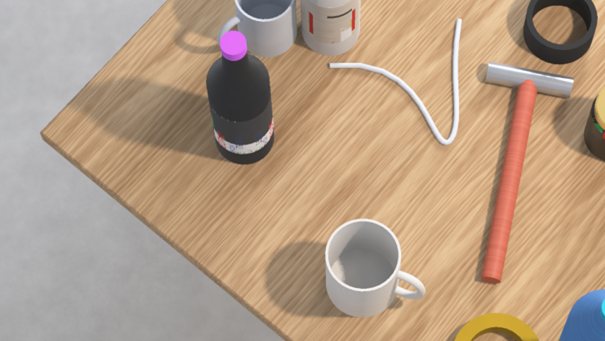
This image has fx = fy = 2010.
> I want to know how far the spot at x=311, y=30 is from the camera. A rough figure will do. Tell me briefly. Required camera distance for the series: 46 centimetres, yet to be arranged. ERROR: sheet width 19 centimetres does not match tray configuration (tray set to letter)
About 255 centimetres.
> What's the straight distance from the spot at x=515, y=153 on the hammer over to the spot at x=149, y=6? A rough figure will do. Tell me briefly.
Roughly 124 centimetres.
